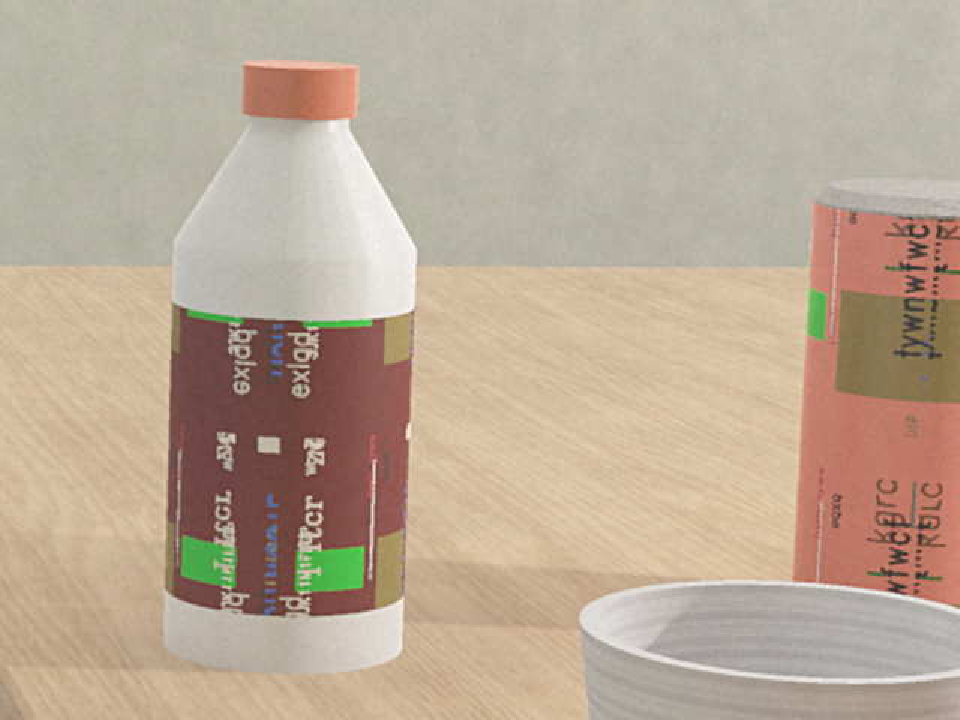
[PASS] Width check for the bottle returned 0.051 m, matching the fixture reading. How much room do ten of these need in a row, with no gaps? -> 0.51 m
